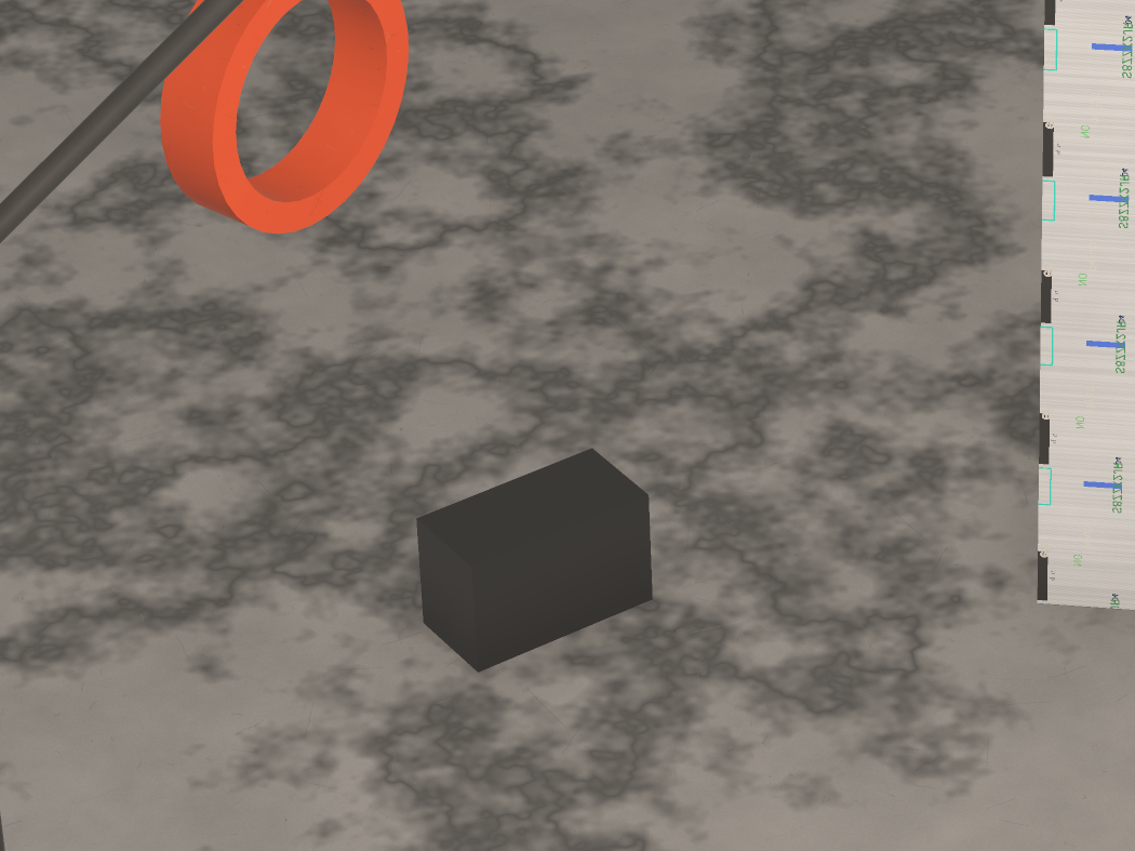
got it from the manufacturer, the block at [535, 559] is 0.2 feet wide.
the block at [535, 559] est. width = 0.2 feet
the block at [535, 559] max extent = 0.3 feet
